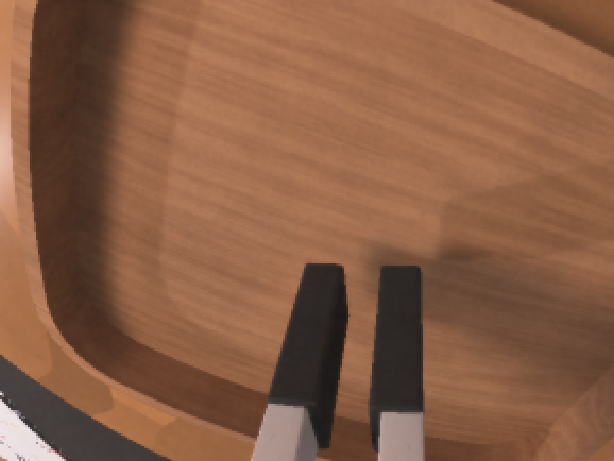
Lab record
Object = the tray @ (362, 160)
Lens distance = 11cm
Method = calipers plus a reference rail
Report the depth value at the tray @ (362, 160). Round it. 11cm, going by the figure you gave.
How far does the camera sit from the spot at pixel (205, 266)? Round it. 14cm from the camera.
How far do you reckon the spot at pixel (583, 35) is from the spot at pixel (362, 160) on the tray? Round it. Straight line: 6cm.
